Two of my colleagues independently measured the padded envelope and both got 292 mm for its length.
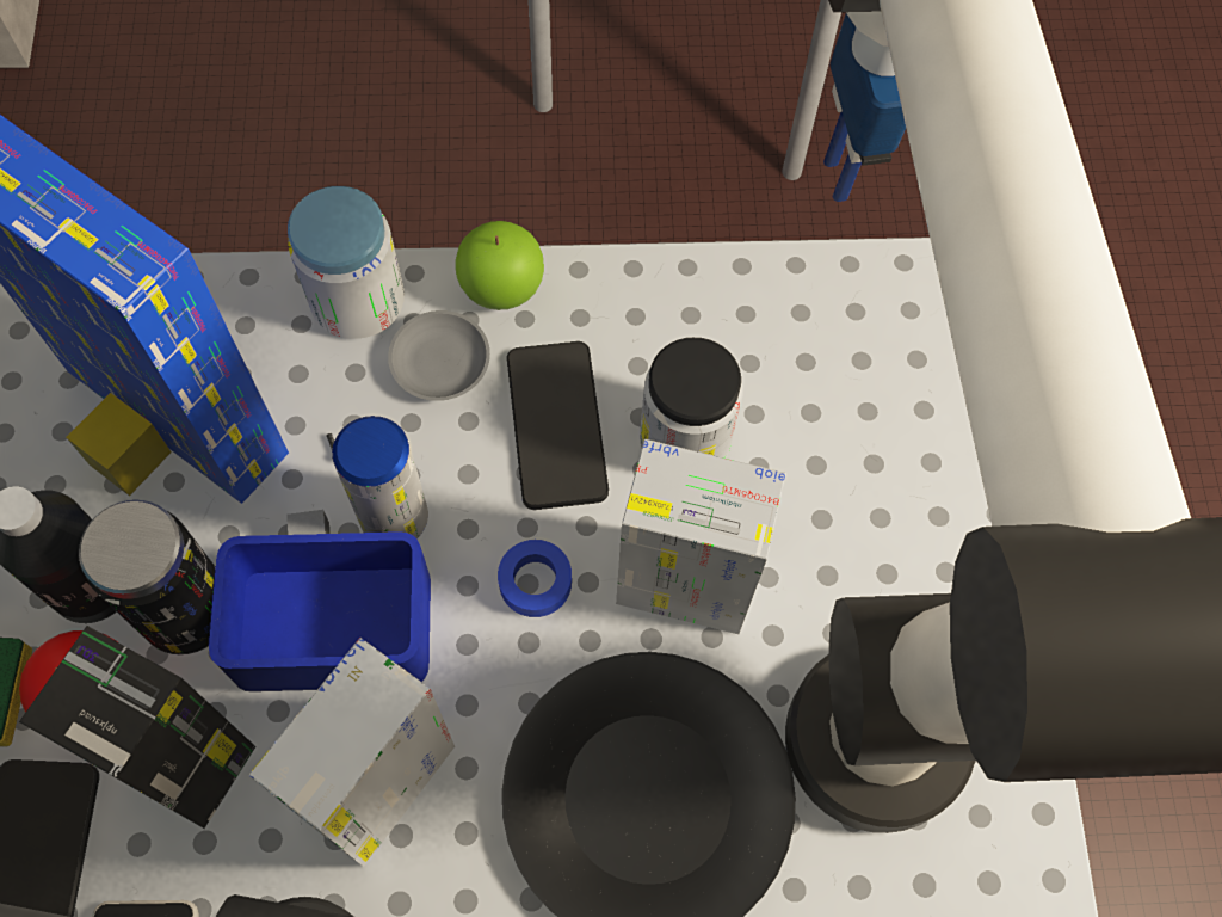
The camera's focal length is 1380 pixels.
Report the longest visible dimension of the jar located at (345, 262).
125 mm

